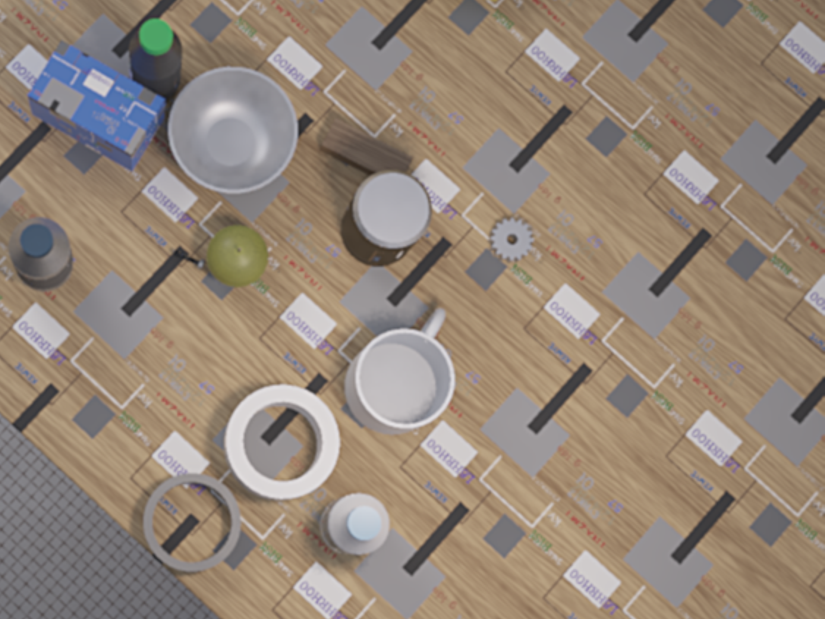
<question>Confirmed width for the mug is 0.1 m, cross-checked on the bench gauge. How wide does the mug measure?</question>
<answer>The stated value is 0.1 m.</answer>
